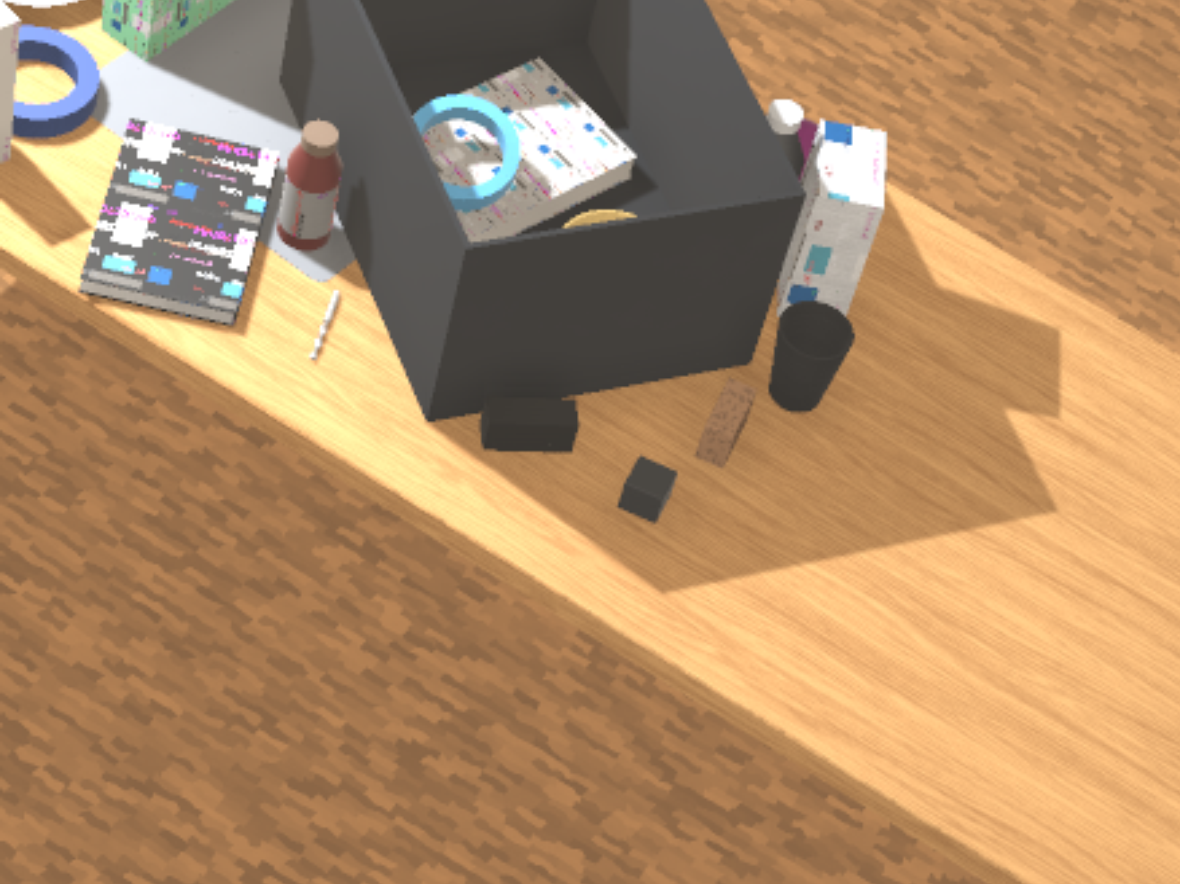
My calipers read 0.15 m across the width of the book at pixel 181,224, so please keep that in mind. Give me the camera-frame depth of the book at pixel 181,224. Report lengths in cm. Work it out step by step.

Physical span ~ 15.0 cm (your figure)
Edges: (103, 202), (256, 243)
Span in pixels = sqrt((256 - 103)**2 + (243 - 202)**2) = 158 px
Focal length ~ 3540 px
Depth = focal length * physical span / span in pixels = 3540 * 15.0 / 158 = 336.1 cm
